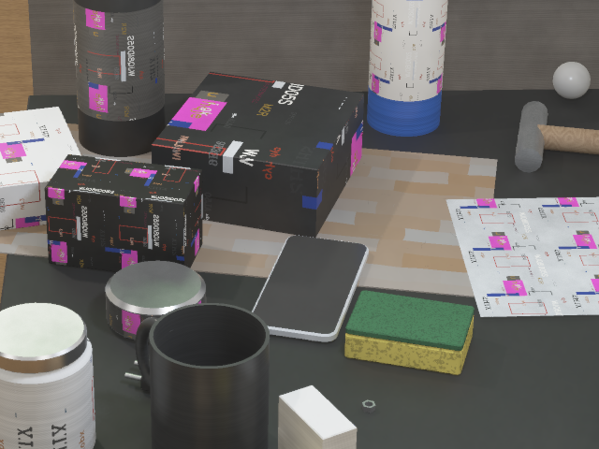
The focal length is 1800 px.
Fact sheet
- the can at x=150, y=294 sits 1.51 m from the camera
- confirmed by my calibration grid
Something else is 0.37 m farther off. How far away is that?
1.88 m
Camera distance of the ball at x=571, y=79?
About 1.92 m
